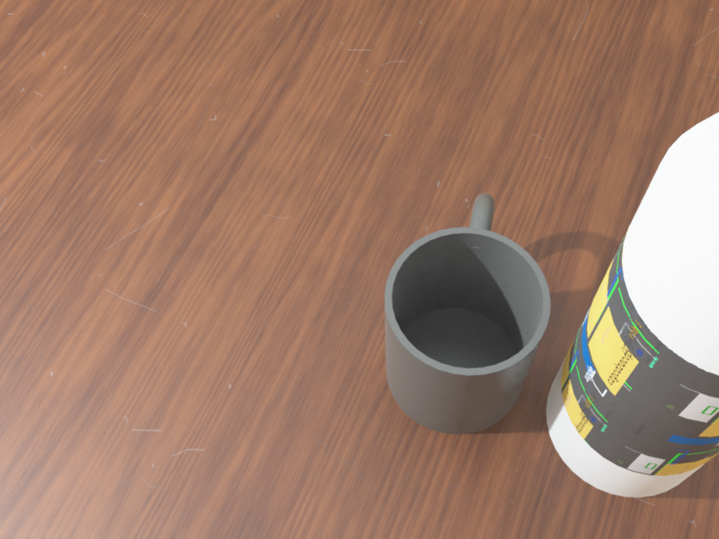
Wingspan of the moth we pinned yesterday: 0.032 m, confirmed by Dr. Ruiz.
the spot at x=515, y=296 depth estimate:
0.38 m.
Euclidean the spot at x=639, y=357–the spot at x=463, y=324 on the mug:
0.153 m.
